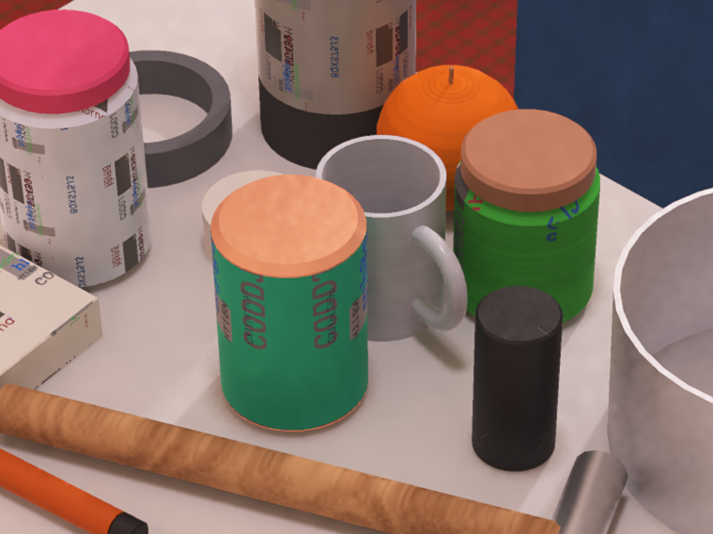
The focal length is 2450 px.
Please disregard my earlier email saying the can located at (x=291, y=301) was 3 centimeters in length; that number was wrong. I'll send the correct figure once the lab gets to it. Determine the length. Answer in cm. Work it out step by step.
Depth ~ 119.2 cm
Endpoints: (286, 174), (294, 430)
Size in pixels = sqrt((294 - 286)**2 + (430 - 174)**2) = 256 px
True size = depth * size in pixels / focal length = 119.2 * 256 / 2450 = 12.5 cm
